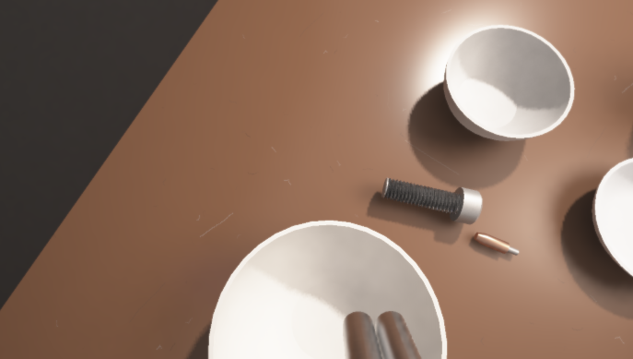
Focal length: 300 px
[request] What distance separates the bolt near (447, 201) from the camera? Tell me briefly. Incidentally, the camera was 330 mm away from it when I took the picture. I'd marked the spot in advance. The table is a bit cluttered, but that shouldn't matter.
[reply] No need to estimate: it's 330 mm.
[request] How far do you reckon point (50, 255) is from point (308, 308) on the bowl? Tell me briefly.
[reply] I get 301 mm.
